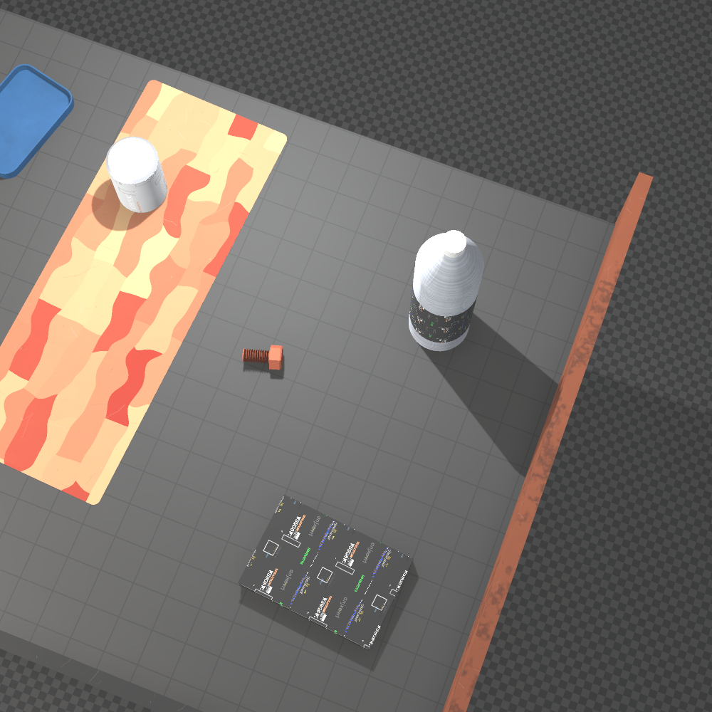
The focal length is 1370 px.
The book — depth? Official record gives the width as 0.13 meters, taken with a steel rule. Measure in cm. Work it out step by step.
Actual size = 13.0 cm (your figure)
Edge pixels: (303, 616), (348, 526)
Apparent size = sqrt((348 - 303)**2 + (616 - 526)**2) = 101 px
Distance = focal length * actual size / apparent size = 1370 * 13.0 / 101 = 176.3 cm
